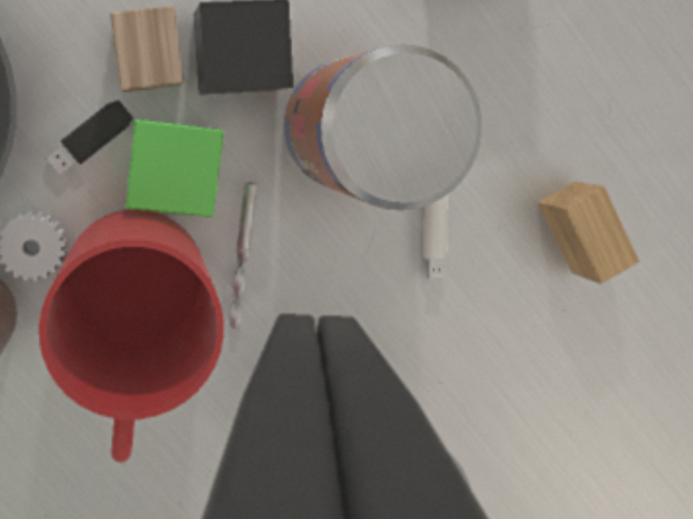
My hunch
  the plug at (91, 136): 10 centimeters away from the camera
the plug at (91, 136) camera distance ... 44 centimeters.
